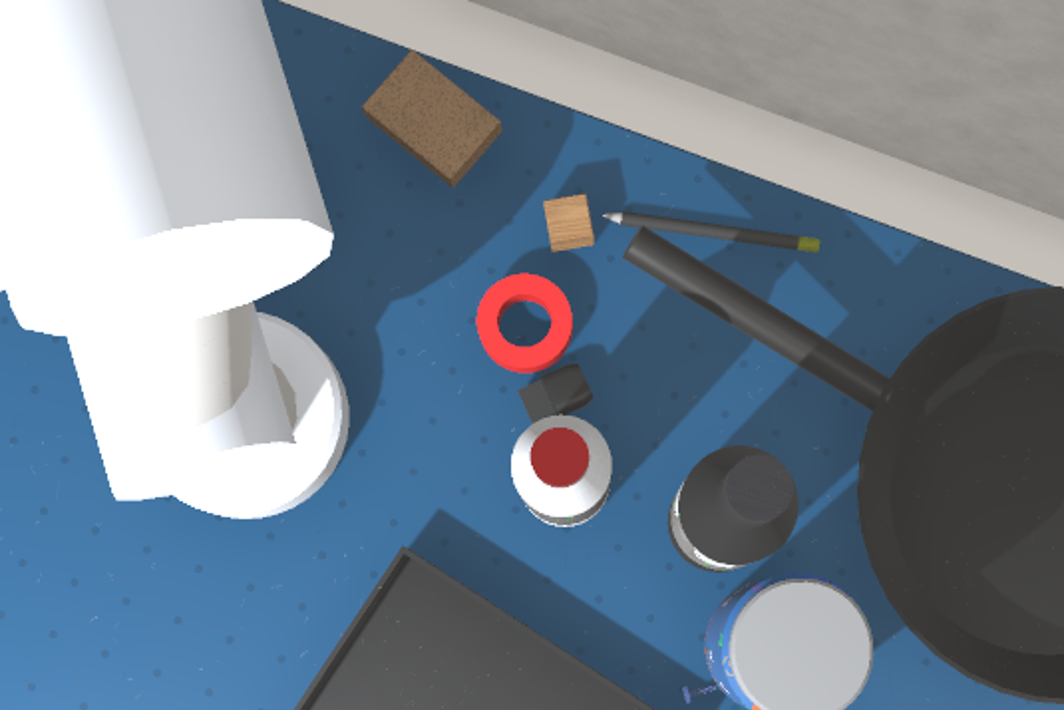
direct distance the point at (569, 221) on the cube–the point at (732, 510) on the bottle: 28cm
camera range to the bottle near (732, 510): 68cm
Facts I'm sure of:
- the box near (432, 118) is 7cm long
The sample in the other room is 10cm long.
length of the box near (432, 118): 7cm
